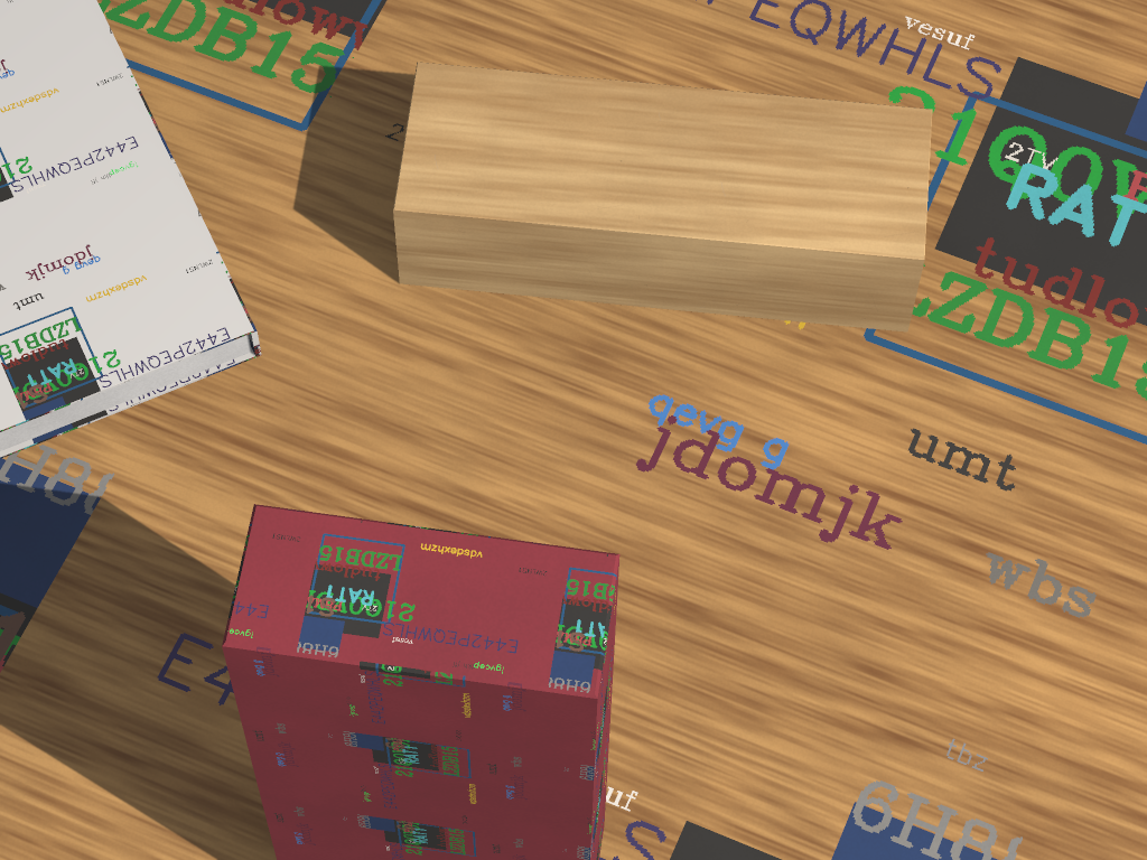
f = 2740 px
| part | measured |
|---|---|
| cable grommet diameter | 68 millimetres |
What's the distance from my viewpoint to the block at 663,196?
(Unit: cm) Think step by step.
Real span ≈ 16.6 cm
Opposite edges: (399, 172), (925, 221)
Apparent span = √((925 − 399)² + (221 − 172)²) = 528 px
Depth = focal length × real span / apparent span = 2740 × 16.6 / 528 = 86.1 cm
